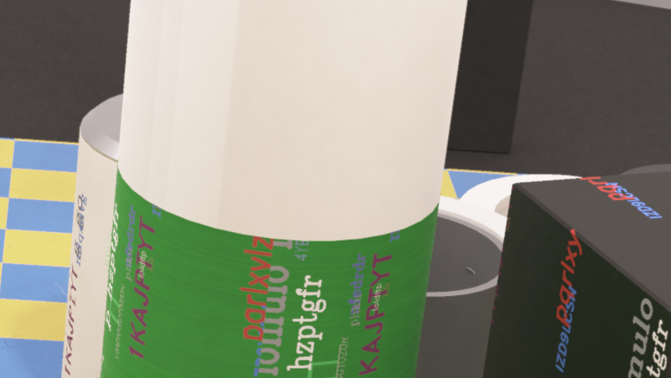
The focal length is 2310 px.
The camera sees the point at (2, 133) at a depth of 338cm.
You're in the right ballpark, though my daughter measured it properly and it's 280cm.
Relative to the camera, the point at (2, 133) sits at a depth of 280cm.
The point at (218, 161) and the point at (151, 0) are 4cm apart.
